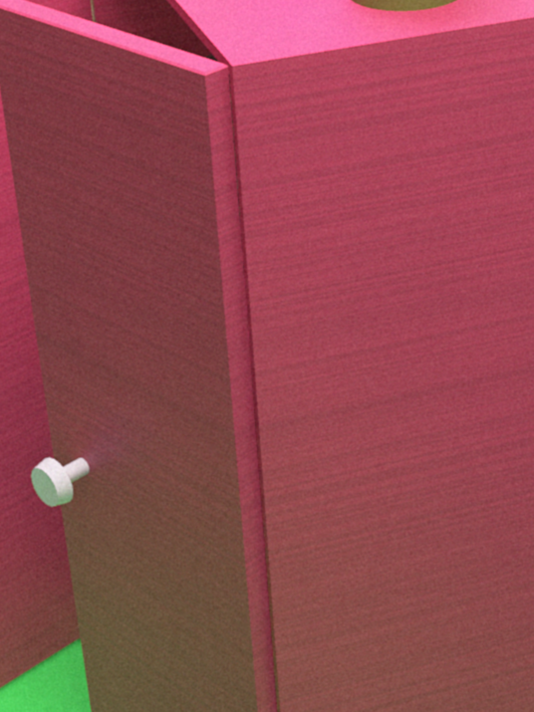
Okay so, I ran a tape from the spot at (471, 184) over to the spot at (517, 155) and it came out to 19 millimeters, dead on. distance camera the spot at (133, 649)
733 millimeters

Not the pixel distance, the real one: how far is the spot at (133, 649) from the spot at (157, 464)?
113 millimeters

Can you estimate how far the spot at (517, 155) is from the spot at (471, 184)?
19 millimeters

